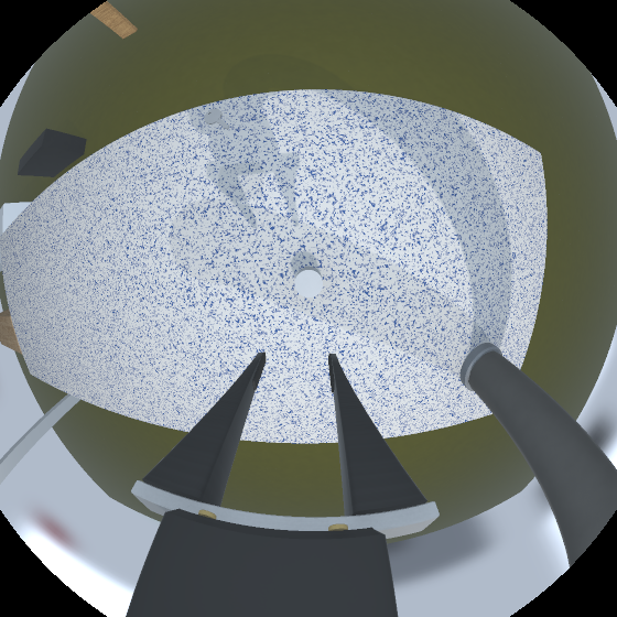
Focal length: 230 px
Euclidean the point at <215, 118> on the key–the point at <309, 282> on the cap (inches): 10.2
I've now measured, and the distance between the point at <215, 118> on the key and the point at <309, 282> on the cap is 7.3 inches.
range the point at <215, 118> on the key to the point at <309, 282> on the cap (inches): 7.3
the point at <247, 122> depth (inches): 6.2
